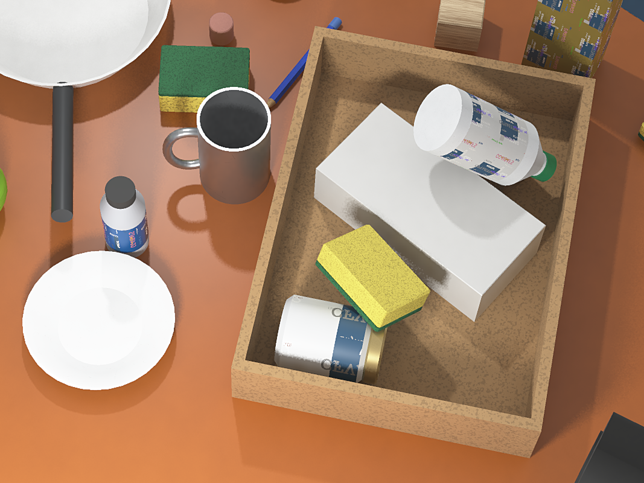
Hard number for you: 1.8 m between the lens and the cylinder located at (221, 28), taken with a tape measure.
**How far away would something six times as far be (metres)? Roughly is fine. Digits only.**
10.8

